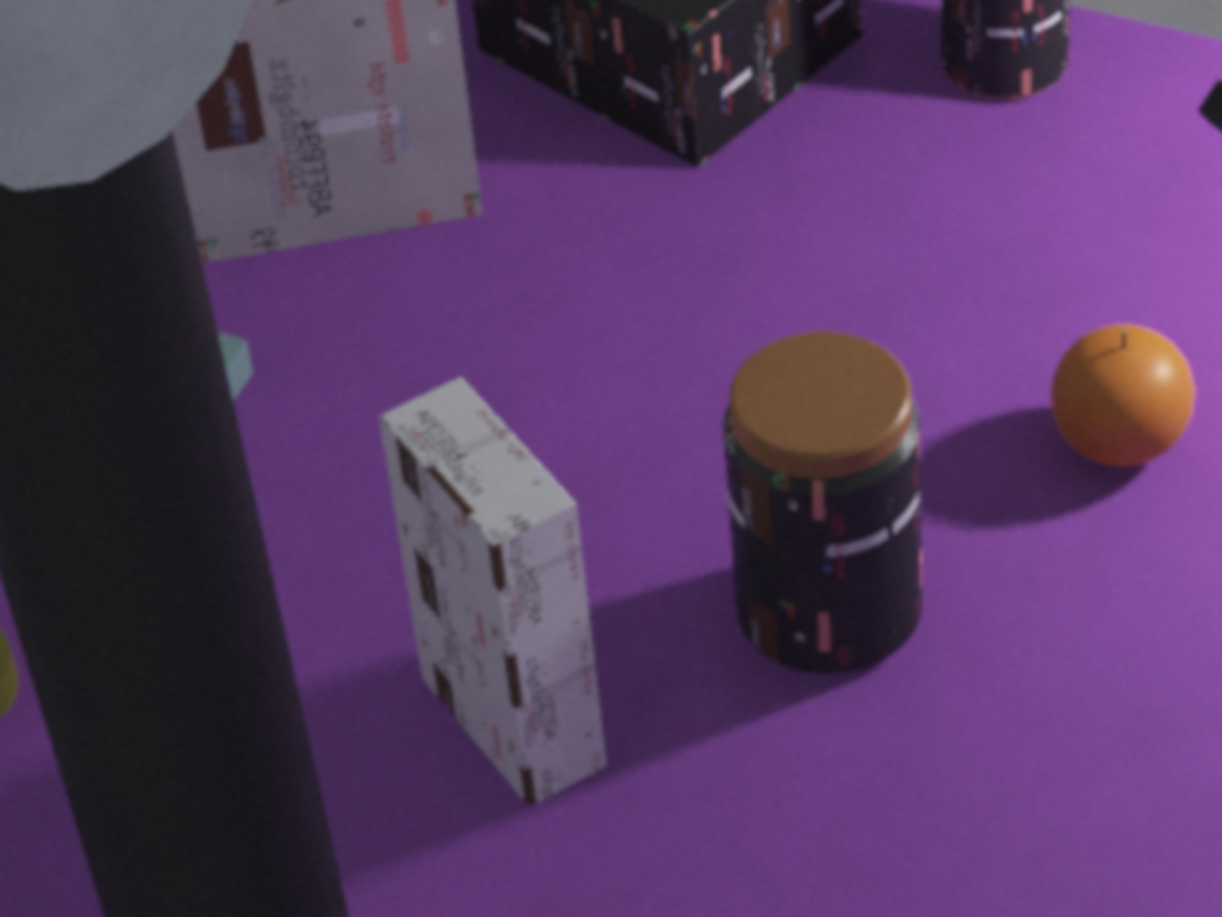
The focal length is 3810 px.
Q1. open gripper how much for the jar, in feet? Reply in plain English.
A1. The jar has a width of 0.3 ft.

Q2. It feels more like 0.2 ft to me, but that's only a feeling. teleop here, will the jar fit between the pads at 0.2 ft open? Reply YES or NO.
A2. NO

